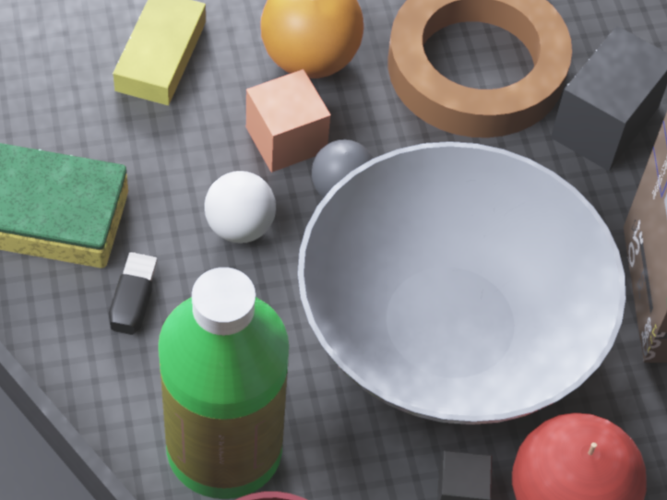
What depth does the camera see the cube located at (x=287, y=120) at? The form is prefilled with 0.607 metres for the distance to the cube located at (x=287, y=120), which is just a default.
0.993 metres
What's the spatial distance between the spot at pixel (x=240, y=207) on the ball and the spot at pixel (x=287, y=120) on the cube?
0.07 metres
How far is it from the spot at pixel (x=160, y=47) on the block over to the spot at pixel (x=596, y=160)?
0.286 metres
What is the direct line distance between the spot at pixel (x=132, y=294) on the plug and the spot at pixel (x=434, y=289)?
0.179 metres
